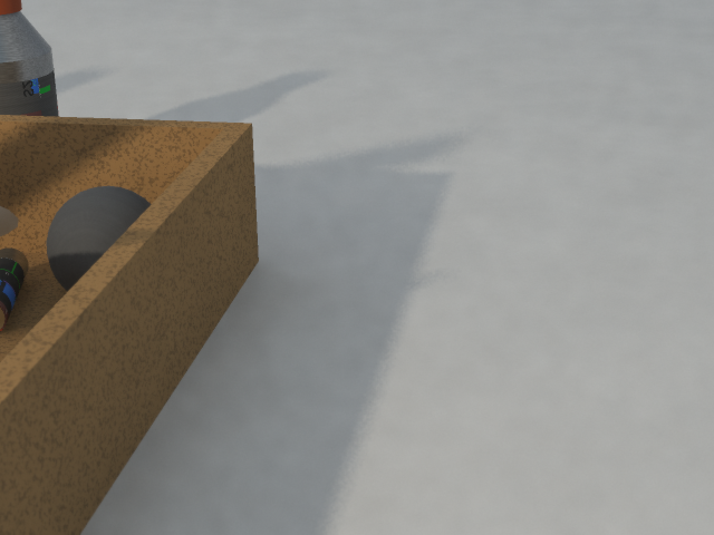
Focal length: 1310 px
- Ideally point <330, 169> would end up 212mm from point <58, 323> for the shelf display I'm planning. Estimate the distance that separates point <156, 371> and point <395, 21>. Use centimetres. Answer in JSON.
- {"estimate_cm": 78.6}
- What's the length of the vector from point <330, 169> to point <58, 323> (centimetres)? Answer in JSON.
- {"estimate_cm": 41}
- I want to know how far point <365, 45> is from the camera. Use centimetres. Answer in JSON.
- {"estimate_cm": 116.1}
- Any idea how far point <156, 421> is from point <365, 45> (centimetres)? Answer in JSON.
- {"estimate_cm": 69}
